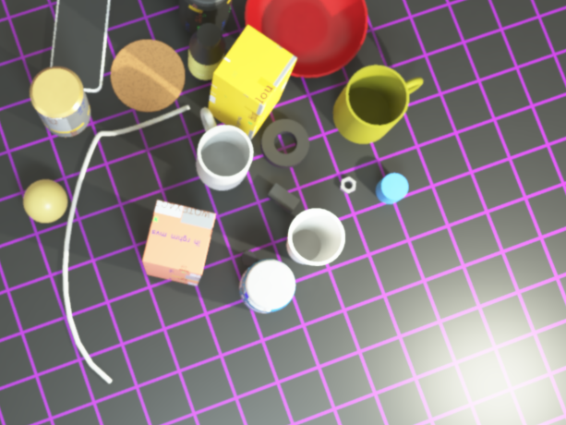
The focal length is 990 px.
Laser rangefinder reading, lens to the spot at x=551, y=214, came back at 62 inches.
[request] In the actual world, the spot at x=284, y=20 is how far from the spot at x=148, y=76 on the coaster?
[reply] 9.2 inches
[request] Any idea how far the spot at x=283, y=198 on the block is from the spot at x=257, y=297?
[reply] 7.2 inches
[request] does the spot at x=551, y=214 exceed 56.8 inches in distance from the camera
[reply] Yes
